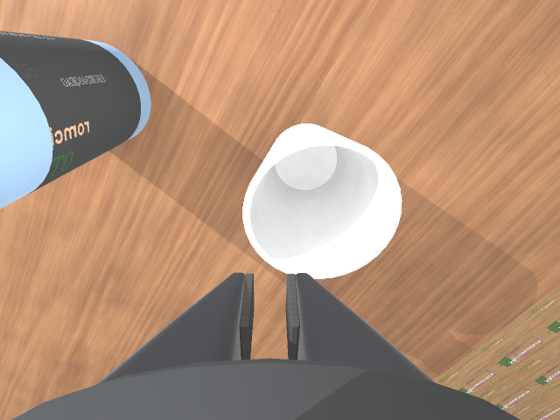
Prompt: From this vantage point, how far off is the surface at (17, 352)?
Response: Approximately 279 mm

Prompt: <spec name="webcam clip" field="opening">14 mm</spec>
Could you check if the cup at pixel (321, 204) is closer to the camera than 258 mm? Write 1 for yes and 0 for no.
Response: 1

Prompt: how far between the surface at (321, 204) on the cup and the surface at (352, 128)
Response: Approximately 53 mm

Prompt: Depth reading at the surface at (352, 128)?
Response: Approximately 190 mm

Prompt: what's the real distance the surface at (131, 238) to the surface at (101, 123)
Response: Approximately 116 mm

